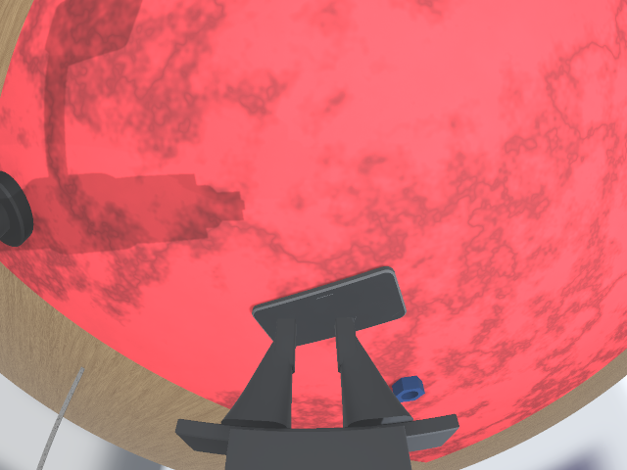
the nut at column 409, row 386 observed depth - 0.362 m
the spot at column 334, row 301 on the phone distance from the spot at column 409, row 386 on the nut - 0.192 m
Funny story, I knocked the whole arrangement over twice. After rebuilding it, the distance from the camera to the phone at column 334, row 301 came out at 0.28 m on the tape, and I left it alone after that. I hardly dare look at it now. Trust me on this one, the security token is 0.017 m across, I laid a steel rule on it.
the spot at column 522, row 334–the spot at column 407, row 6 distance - 0.4 m
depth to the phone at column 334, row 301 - 0.28 m
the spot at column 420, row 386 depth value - 0.363 m
